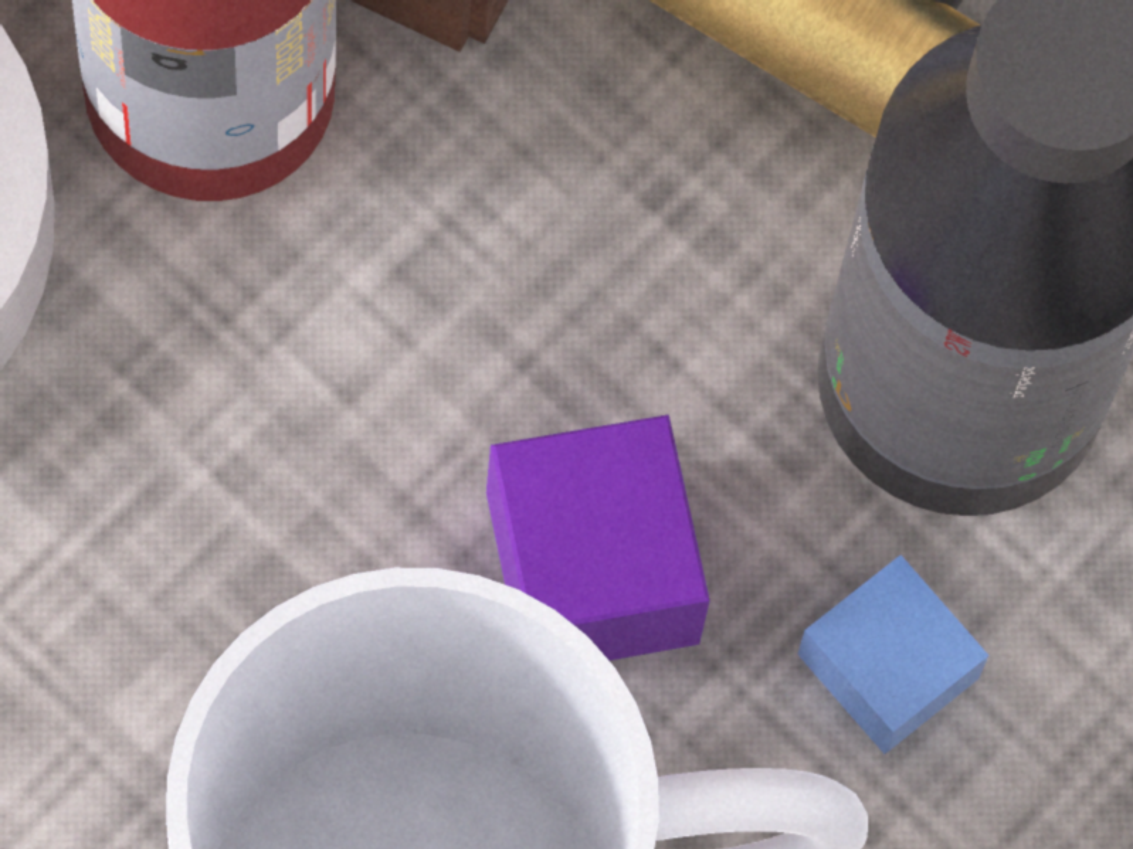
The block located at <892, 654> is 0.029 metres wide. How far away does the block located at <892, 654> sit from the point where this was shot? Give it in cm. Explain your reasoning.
Actual size = 2.9 cm (given)
Endpoints: (838, 701), (946, 607)
Apparent size = sqrt((946 - 838)^2 + (701 - 607)^2) = 143 px
Focal length ≈ 4990 px
Distance from the camera = focal length * actual size / apparent size = 4990 * 2.9 / 143 = 101.2 cm
